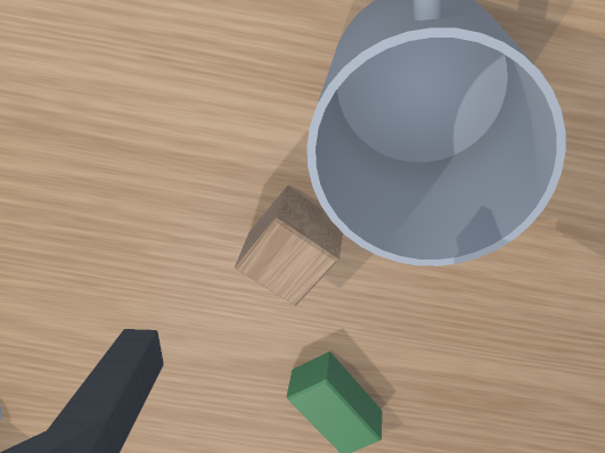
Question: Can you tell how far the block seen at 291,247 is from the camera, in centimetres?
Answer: 29

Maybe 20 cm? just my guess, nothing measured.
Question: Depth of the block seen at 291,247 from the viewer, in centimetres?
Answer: 29

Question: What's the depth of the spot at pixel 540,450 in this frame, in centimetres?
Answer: 39.7

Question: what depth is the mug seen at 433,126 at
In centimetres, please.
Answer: 28.4

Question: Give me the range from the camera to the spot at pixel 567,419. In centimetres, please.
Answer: 37.9

